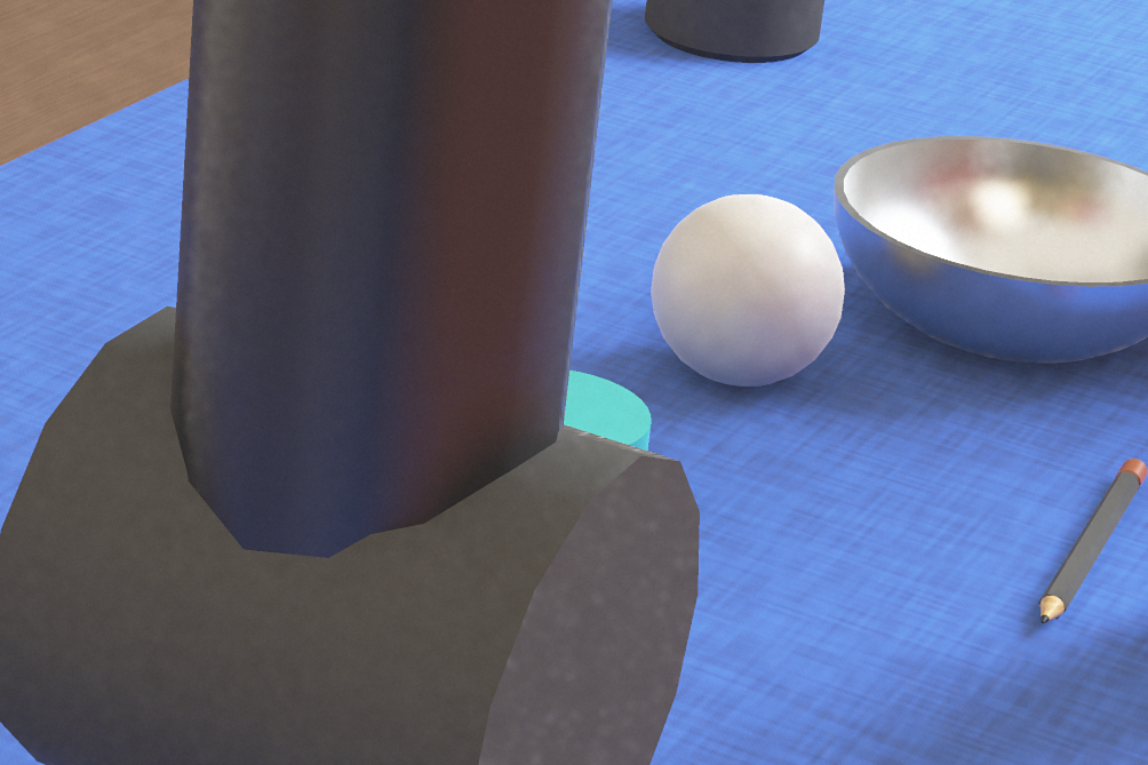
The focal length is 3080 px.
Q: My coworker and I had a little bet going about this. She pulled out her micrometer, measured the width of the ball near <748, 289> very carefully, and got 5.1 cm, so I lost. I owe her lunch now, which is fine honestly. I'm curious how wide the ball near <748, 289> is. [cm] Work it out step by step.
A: True span = 5.1 cm (from the question)
So the width is 5.1 cm.
